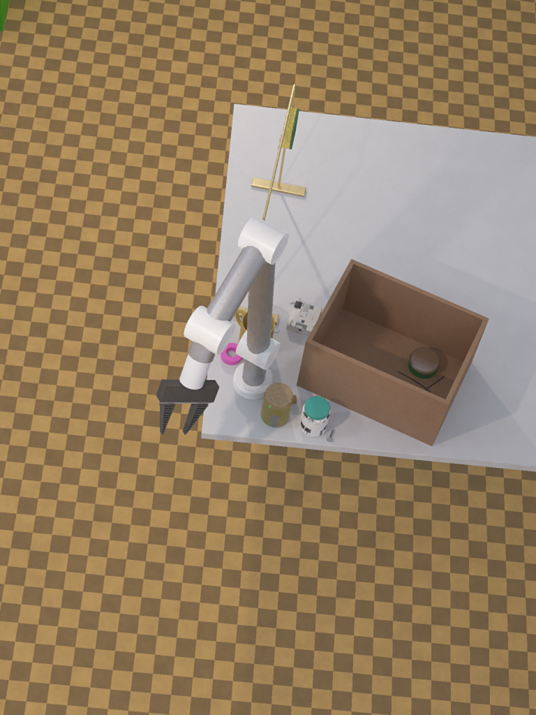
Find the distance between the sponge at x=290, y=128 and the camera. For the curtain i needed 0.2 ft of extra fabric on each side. 13 ft
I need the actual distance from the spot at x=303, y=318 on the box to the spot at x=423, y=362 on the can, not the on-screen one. 1.2 ft
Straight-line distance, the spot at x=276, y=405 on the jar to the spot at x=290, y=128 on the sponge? 2.4 ft
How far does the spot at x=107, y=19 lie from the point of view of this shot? 19 ft
